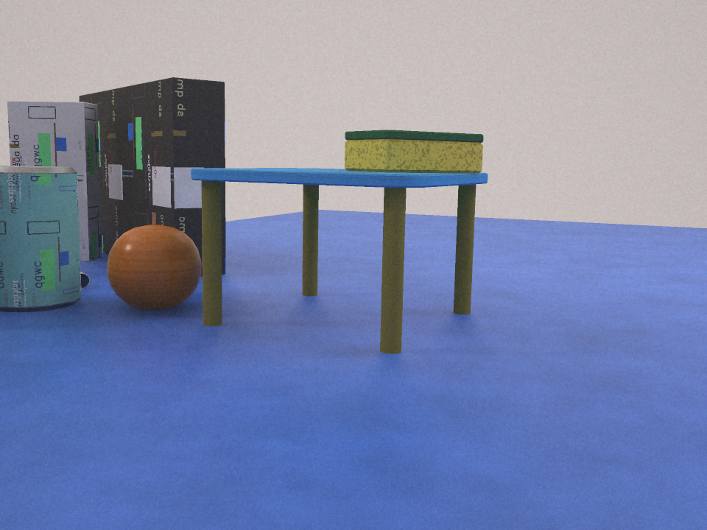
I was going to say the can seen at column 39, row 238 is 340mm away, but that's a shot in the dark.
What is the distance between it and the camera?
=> 546mm
